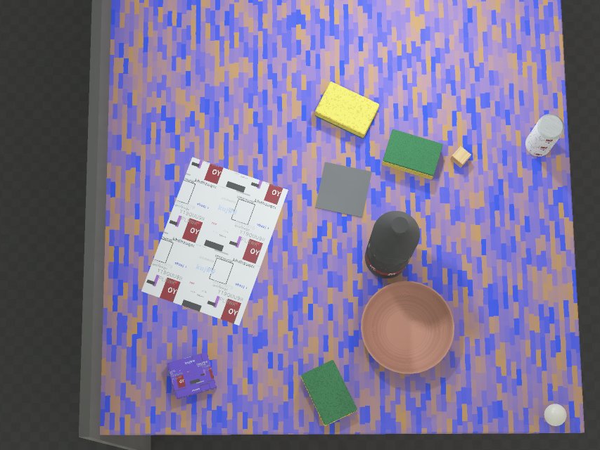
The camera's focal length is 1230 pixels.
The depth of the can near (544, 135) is 2.42 metres.
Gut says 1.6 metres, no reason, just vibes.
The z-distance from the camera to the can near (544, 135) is 2.42 metres.
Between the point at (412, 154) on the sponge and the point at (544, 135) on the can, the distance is 0.27 metres.
